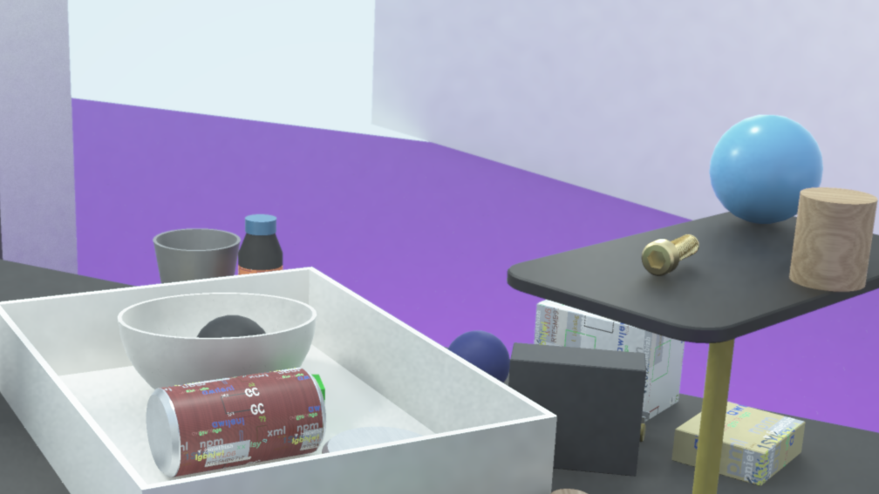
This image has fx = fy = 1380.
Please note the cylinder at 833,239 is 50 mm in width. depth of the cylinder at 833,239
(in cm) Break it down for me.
Actual size ≈ 5.0 cm (from the question)
Endpoints: (794, 234), (870, 244)
Size in the image = √((870 - 794)² + (244 - 234)²) = 77 px
Distance = focal length · actual size / size in the image = 1380 · 5.0 / 77 = 89.6 cm
